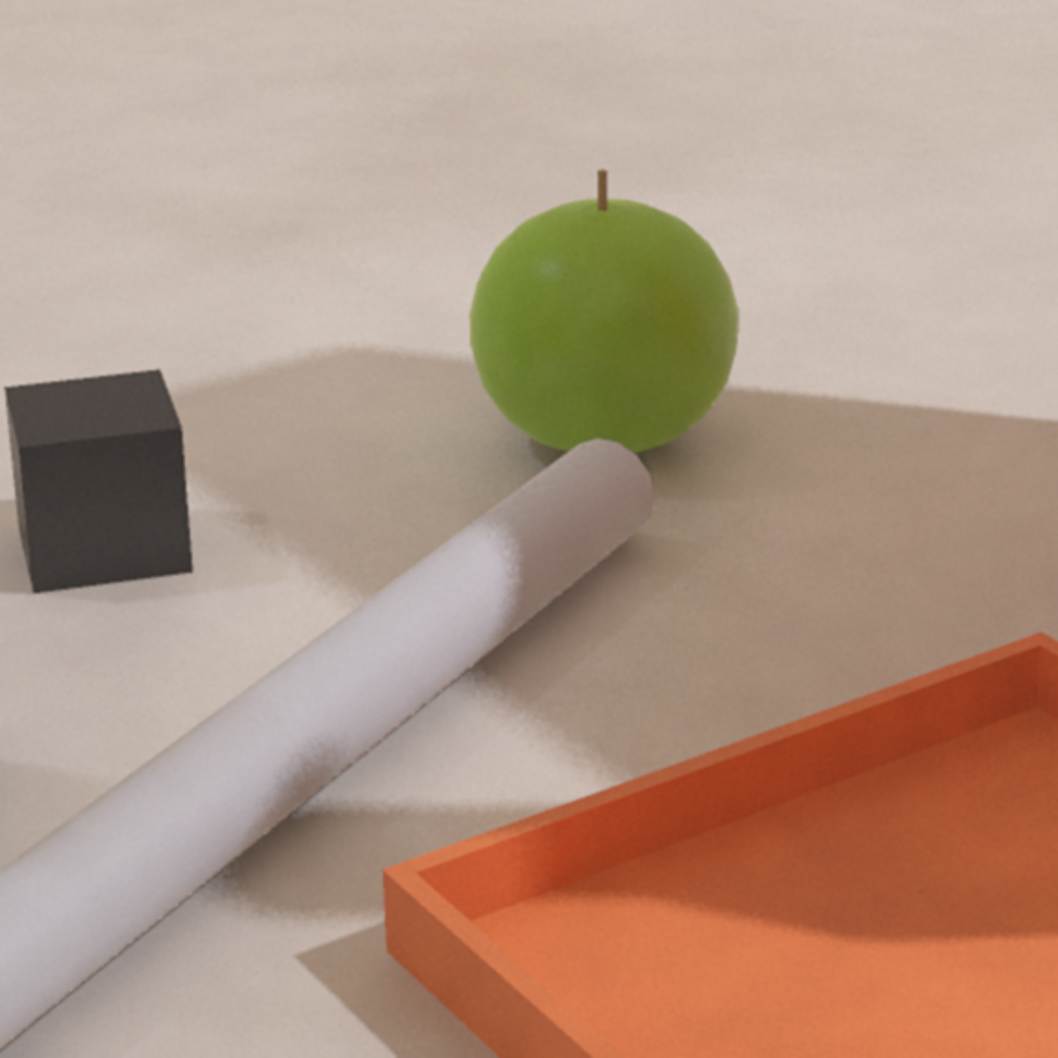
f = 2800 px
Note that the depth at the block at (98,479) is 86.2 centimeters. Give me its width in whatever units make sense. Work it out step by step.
Distance: about 86.2 cm (as stated)
Edge pixels: (16, 490), (183, 471)
Size in pixels = sqrt((183 - 16)^2 + (490 - 471)^2) = 168 px
True size = distance * size in pixels / focal length = 86.2 * 168 / 2800 = 5.2 cm
